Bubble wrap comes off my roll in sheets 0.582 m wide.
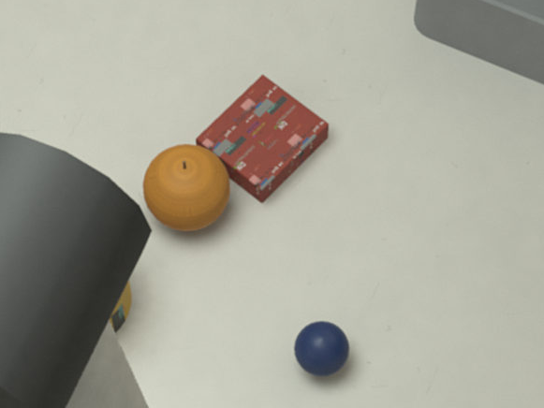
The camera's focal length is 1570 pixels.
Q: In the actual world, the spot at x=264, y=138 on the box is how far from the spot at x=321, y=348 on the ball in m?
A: Estimated: 0.2 m.
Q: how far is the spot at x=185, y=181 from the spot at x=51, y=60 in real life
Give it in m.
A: Just about 0.207 m.
